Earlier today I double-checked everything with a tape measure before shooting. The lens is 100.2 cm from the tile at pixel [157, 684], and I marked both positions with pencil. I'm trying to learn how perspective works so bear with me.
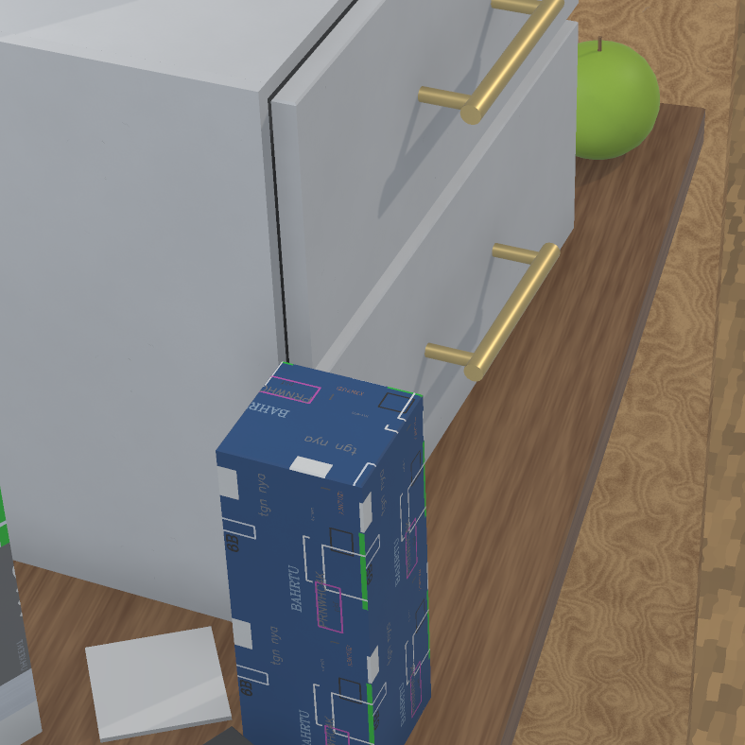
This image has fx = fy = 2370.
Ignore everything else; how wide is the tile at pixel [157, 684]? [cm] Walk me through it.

Distance from the camera = 100.2 cm (given)
Opposite edges: (93, 695), (221, 673)
Apparent size = sqrt((221 - 93)**2 + (695 - 673)**2) = 130 px
Physical size = distance from the camera * apparent size / focal length = 100.2 * 130 / 2370 = 5.5 cm
